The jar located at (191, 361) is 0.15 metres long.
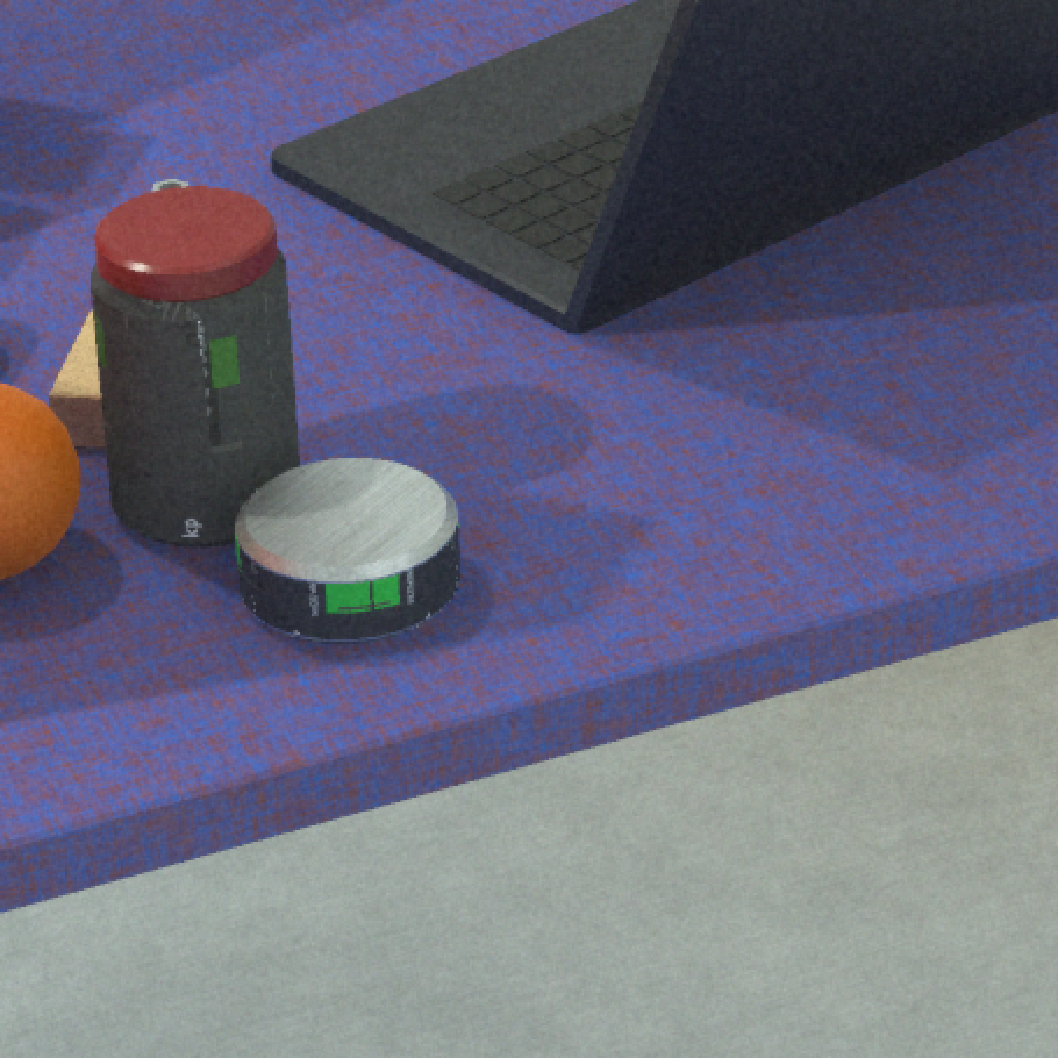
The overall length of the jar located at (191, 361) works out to 0.15 metres.
